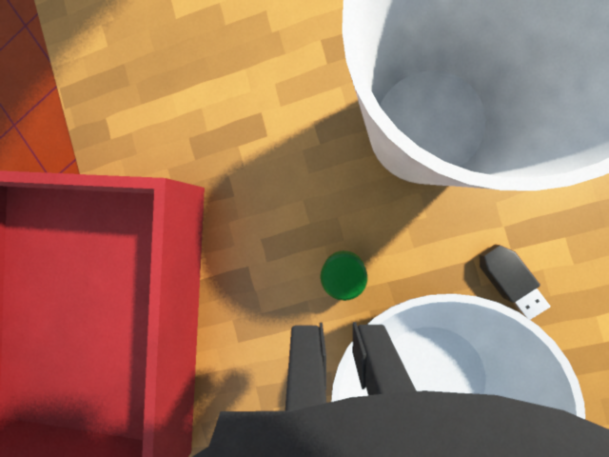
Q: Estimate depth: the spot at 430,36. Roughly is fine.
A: Somewhere near 14 cm.
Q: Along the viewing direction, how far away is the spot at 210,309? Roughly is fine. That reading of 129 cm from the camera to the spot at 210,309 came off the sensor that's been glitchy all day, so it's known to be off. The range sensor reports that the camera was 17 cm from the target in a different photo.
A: Somewhere near 18 cm.
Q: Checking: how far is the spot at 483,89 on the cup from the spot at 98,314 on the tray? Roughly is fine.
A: My estimate is 24 cm.
